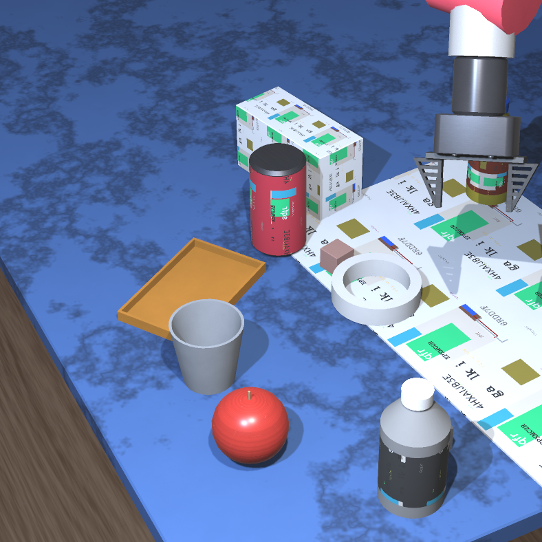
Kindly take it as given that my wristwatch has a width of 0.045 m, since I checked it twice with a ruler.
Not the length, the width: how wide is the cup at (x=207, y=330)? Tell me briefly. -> Around 0.07 m across.
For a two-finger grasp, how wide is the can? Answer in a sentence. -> It's about 0.07 m across.
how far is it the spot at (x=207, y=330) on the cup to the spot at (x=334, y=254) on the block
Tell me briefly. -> Around 0.2 m.
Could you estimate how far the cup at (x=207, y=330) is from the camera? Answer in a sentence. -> It's roughly 1.51 m from the lens.
